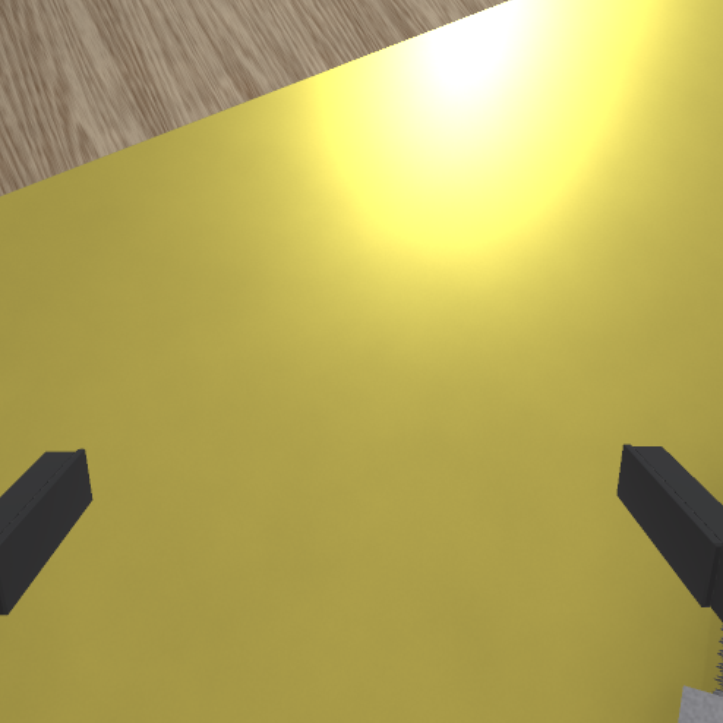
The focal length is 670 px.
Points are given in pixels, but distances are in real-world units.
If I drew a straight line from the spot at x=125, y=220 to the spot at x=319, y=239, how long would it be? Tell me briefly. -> Looks like 0.068 metres.
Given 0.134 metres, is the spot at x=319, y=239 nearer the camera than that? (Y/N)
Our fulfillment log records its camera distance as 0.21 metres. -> N.
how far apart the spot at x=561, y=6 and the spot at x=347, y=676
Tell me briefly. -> I get 0.237 metres.
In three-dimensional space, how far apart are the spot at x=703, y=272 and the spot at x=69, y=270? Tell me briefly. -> 0.196 metres
